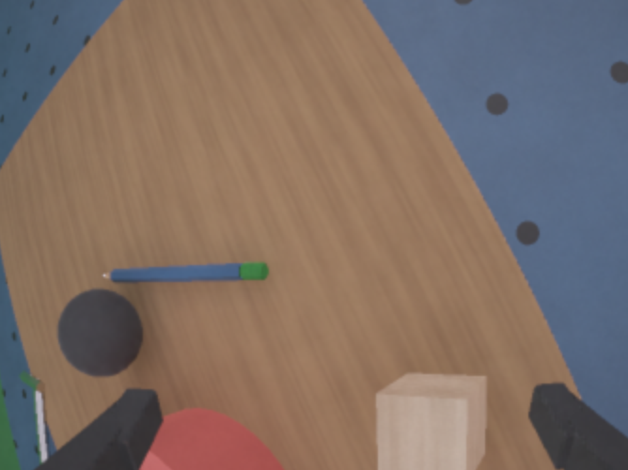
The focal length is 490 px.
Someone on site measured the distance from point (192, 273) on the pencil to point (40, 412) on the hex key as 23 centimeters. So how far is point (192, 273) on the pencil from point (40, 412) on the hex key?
23 centimeters
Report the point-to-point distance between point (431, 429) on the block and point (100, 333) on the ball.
18 centimeters
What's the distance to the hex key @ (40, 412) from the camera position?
35 centimeters
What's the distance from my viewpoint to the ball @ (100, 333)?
24 centimeters
